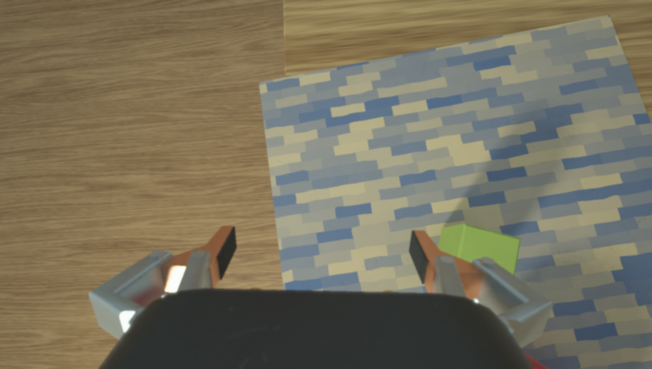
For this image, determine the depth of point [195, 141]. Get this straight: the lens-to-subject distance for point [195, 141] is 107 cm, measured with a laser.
107 cm
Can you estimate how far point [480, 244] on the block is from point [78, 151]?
133.4 cm
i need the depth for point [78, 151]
110.5 cm
